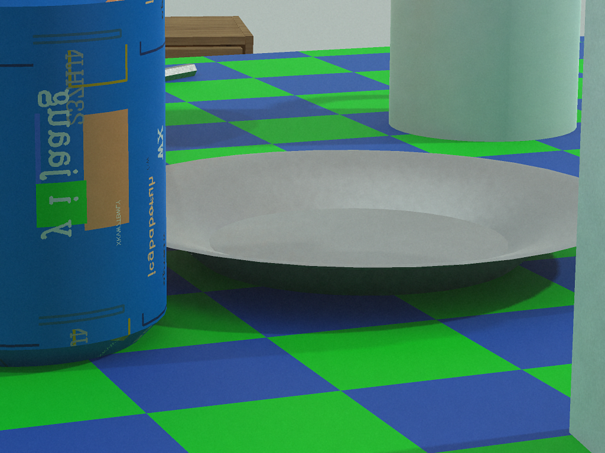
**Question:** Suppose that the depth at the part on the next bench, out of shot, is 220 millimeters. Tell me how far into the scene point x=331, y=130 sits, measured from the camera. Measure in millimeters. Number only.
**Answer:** 831

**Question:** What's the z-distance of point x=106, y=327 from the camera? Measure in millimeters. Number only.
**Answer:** 525

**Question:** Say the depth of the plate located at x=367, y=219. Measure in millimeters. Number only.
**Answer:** 665

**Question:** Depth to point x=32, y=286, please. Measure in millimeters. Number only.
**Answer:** 514

